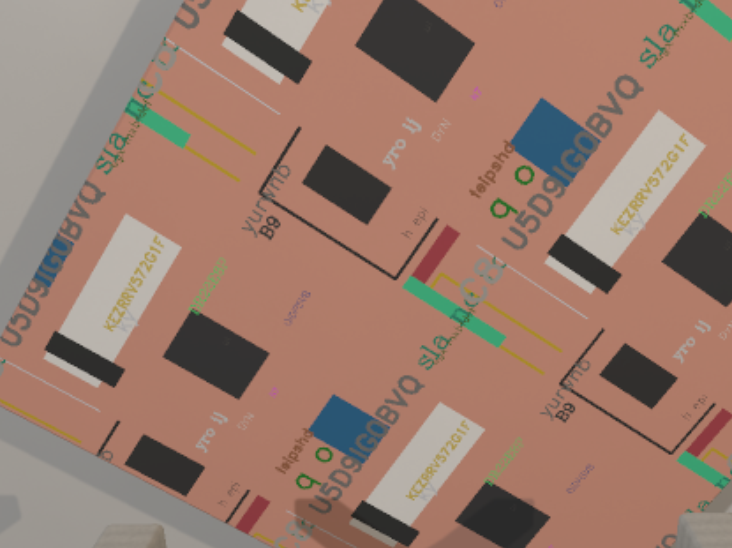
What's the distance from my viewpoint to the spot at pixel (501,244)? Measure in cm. The depth of the spot at pixel (501,244) is 14.5 centimeters.
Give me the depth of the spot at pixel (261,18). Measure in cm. Seen from the camera, the spot at pixel (261,18) lies at a depth of 13.6 centimeters.
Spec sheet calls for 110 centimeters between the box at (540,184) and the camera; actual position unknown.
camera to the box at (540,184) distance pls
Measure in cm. The depth of the box at (540,184) is 14.2 centimeters.
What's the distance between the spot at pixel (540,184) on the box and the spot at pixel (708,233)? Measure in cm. A string stretched from the spot at pixel (540,184) on the box to the spot at pixel (708,233) would measure 3.7 centimeters.
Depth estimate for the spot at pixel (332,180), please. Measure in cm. Measured from the camera, the spot at pixel (332,180) is 14.4 centimeters away.
